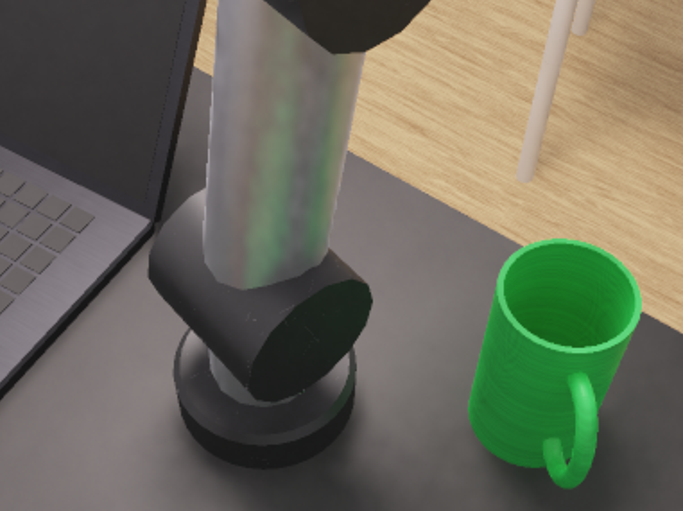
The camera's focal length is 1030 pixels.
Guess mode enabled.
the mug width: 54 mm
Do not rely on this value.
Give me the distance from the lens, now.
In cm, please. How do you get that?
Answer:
True size: about 6.5 cm
Opposite edges: (485, 335), (612, 377)
Size in the image = sqrt((612 - 485)^2 + (377 - 335)^2) = 134 px
Depth = focal length * true size / size in the image = 1030 * 6.5 / 134 = 50.0 cm
